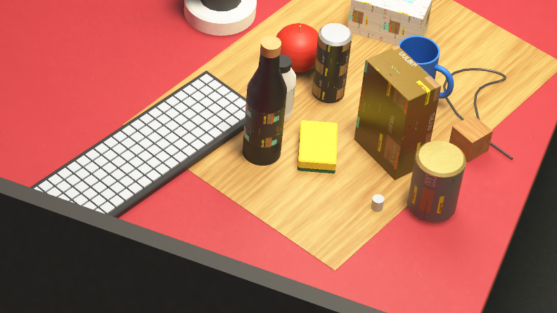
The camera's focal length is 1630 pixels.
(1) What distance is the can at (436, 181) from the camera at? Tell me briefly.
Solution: Depth: 2.39m.
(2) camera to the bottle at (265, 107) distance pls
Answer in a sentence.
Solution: It's about 2.42m away.
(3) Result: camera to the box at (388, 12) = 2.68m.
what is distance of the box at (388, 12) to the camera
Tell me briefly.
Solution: 2.68m, going by the figure you gave.
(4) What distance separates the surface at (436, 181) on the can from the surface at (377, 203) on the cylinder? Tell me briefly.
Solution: Straight line: 0.11m.
